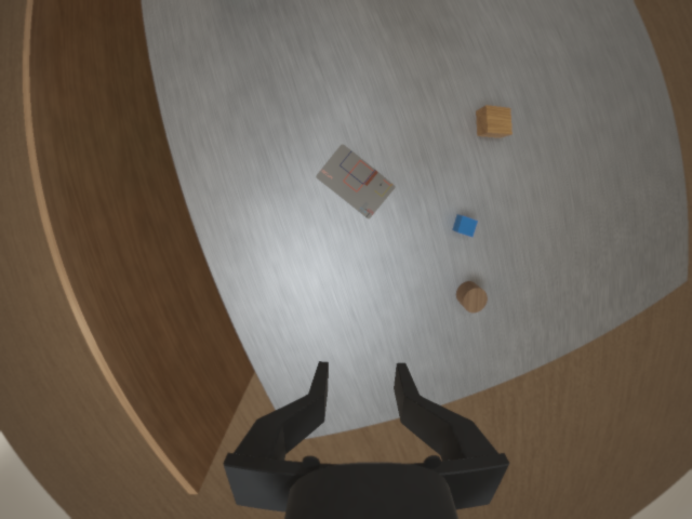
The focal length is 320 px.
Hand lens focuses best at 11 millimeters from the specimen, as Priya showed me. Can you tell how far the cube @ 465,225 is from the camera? approximately 376 millimeters
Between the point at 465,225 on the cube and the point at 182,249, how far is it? approximately 570 millimeters
